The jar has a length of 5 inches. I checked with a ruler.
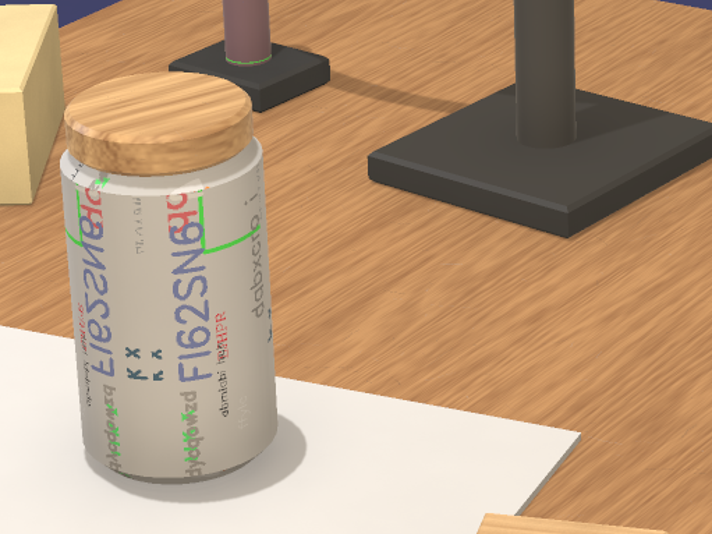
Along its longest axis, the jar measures 5 inches.
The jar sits 33 inches from the camera.
